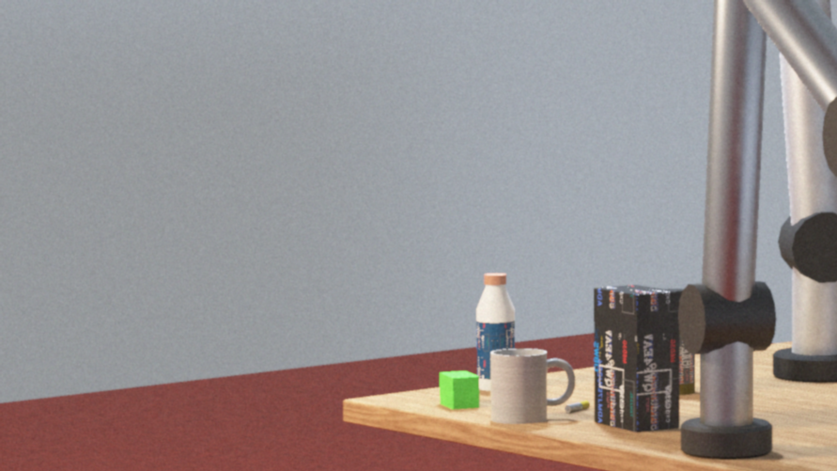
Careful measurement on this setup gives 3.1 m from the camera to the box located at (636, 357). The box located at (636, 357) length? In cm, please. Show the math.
Distance from the camera = 310.0 cm (as stated)
Edge pixels: (636, 285), (636, 431)
Size in the image = 431 - 285 = 146 px
Focal length ≈ 2570 px
Actual size = distance from the camera * size in the image / focal length = 310.0 * 146 / 2570 = 17.6 cm
